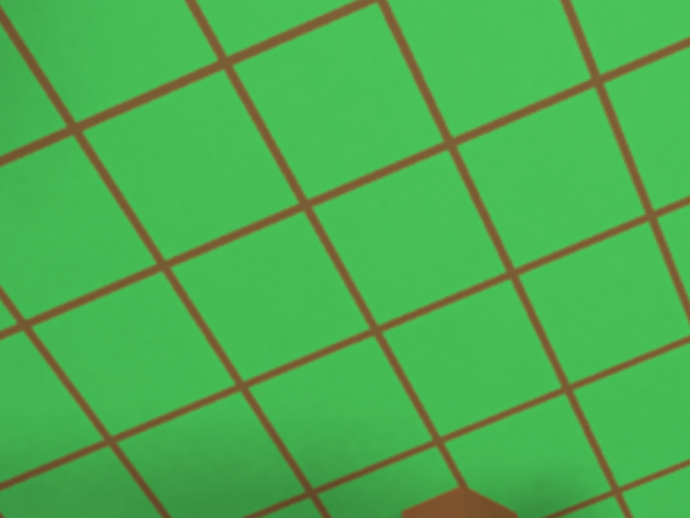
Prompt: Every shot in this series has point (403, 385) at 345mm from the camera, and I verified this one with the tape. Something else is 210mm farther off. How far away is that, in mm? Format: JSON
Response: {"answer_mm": 555}

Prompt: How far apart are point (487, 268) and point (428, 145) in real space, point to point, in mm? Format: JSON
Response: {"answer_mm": 37}

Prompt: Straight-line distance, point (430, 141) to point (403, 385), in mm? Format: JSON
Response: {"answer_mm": 72}

